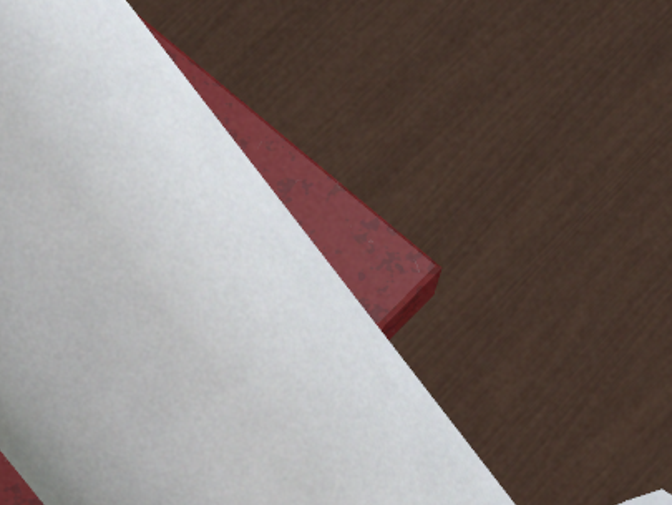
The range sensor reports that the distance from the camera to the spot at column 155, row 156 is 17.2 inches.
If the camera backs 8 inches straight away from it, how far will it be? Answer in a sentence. It works out to 25.2 inches.
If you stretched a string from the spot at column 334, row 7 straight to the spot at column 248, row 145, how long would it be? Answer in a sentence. I get 57.4 inches.
